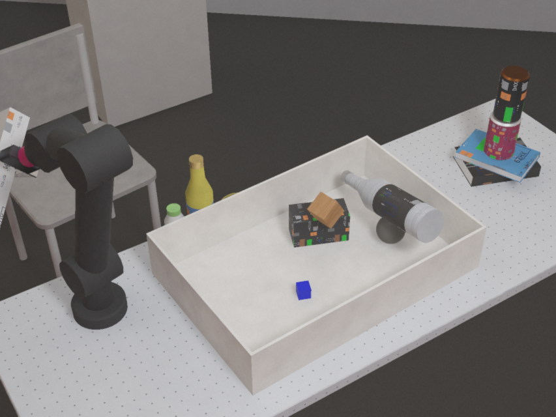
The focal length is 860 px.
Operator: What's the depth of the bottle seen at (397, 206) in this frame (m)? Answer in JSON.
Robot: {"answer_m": 1.84}
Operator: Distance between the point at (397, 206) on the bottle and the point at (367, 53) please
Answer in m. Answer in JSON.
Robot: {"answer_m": 2.64}
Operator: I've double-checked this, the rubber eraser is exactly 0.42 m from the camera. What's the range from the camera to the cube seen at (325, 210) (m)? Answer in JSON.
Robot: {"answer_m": 1.85}
